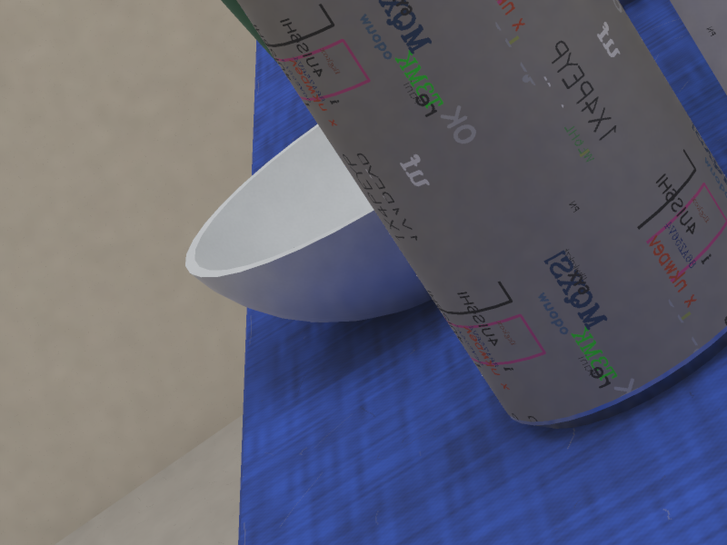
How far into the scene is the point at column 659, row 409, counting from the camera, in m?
0.515 m.
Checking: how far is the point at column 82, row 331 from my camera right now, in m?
3.6 m.
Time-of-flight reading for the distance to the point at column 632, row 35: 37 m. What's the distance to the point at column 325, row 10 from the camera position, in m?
0.496 m.
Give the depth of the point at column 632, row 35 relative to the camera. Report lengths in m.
About 0.519 m, going by the photo. Is 37 m a typo?
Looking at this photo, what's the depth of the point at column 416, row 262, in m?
0.528 m.
